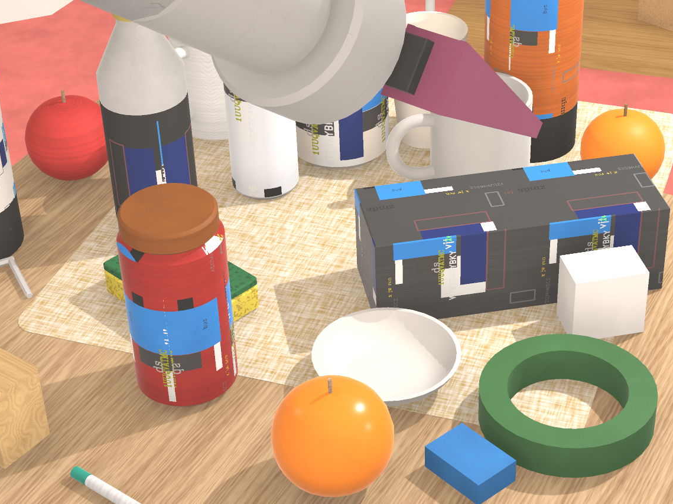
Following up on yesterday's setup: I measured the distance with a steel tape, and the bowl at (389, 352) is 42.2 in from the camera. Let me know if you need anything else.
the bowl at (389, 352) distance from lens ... 42.2 in
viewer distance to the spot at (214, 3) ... 20.6 in
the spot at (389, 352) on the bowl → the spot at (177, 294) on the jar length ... 6.9 in
